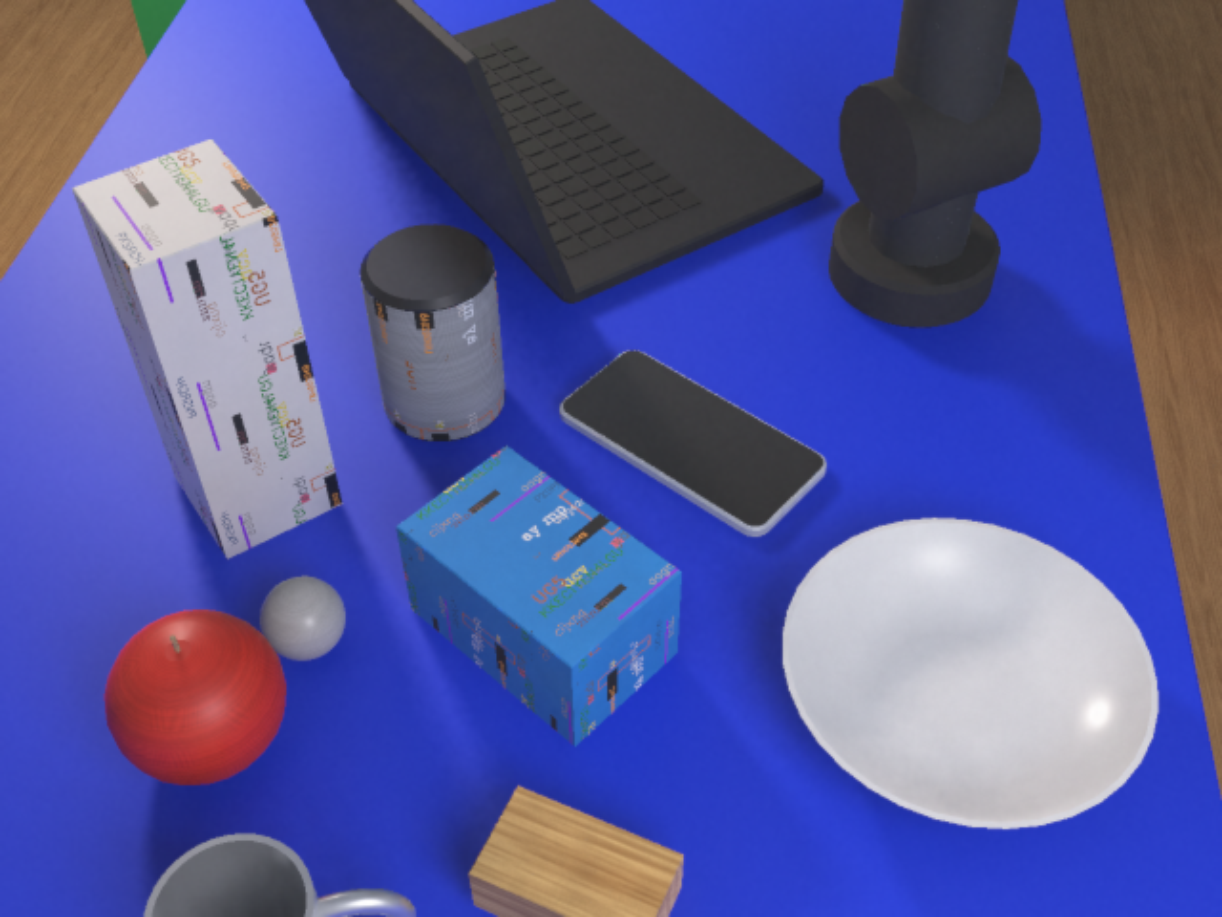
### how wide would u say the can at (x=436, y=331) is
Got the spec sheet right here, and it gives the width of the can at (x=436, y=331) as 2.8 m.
About 2.8 inches, going by the photo. Is 2.8 m a typo?

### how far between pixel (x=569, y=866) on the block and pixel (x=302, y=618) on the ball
Approx. 7.3 inches.

